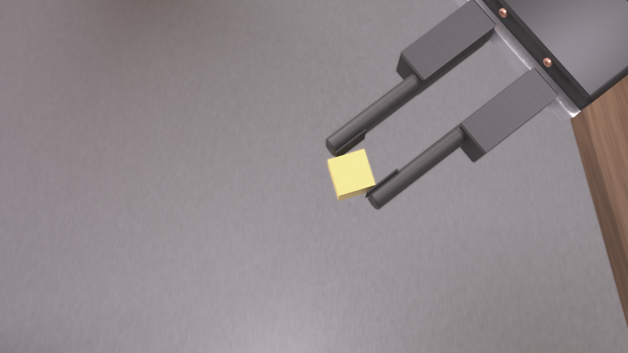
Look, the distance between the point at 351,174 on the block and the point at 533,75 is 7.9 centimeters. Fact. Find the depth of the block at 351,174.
22.9 centimeters
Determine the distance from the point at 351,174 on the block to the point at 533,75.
7.9 centimeters
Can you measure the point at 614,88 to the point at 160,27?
121.6 centimeters
